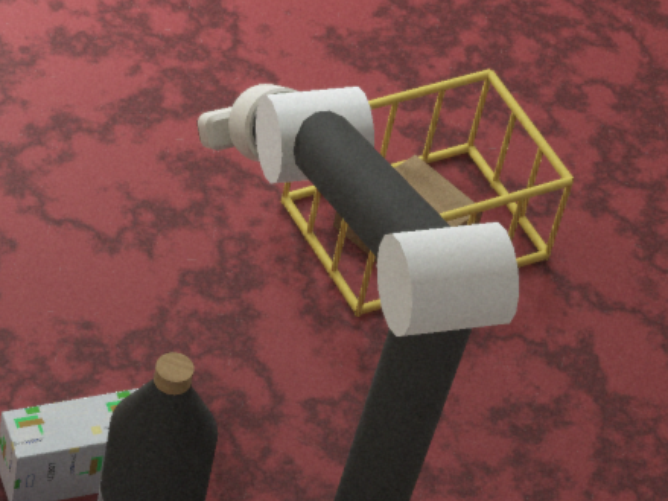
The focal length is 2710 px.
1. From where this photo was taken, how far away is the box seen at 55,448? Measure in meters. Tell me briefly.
I'd estimate 2.35m.
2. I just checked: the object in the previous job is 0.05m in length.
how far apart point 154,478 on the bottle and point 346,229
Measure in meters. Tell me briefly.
Estimated: 0.5m.
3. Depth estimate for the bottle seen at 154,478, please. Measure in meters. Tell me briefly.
The camera is 2.16m from the bottle seen at 154,478.
